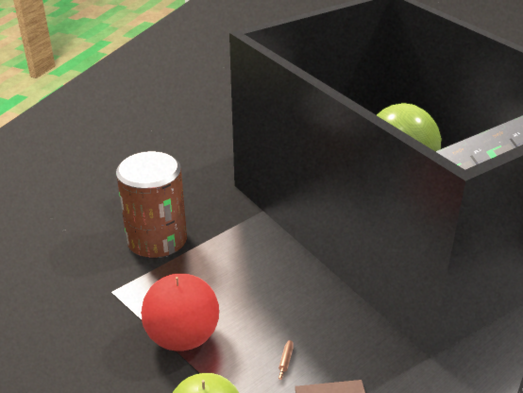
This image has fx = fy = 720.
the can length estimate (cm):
12.6
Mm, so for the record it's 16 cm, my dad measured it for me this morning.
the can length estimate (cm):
16
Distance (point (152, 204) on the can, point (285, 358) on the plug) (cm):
29.9
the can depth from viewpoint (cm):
104.1
